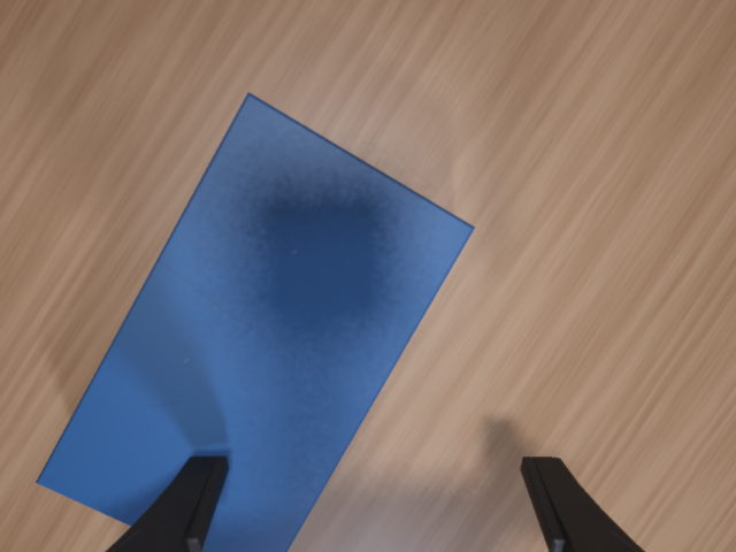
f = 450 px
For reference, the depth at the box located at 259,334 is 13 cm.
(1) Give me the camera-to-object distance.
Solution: 13 cm
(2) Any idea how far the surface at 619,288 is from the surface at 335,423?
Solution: 11.1 cm
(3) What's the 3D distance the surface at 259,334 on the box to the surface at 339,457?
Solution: 4.4 cm
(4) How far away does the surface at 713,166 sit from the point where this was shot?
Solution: 16.1 cm
